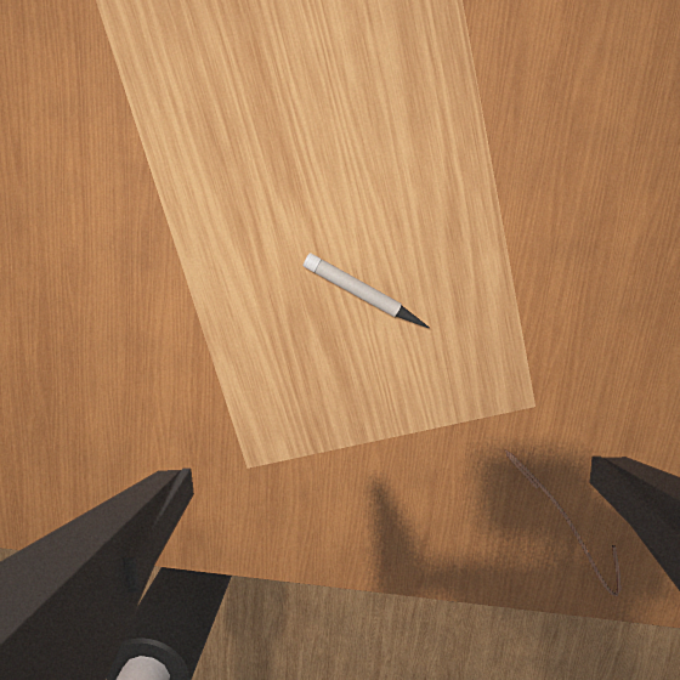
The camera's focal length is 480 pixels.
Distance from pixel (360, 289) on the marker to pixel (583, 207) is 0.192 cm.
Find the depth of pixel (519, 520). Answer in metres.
0.453 meters

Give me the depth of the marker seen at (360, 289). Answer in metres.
0.399 meters

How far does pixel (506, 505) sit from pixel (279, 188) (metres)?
0.353 meters

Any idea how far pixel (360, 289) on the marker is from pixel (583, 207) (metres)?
That 0.192 cm doesn't fit this picture. I'd estimate 0.192 meters.

